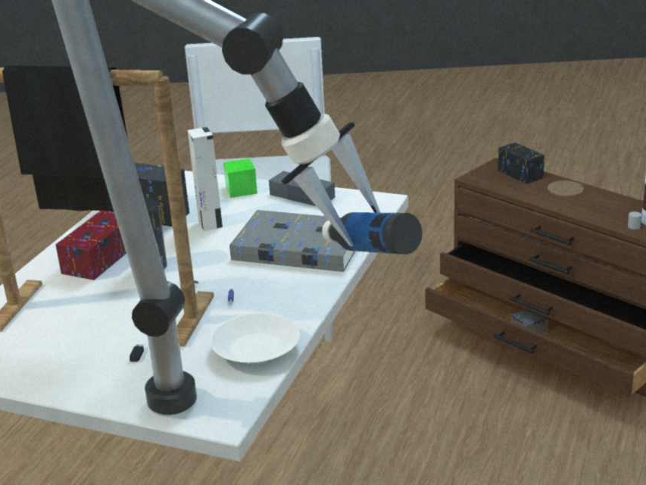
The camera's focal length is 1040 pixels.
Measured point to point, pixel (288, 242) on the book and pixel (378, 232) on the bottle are 0.67 m apart.
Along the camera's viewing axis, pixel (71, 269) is 1.93 m out.
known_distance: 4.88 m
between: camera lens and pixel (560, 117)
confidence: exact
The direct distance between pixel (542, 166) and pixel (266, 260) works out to 1.42 m.
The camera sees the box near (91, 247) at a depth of 1.93 m.
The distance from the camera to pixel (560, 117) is 4.88 m.
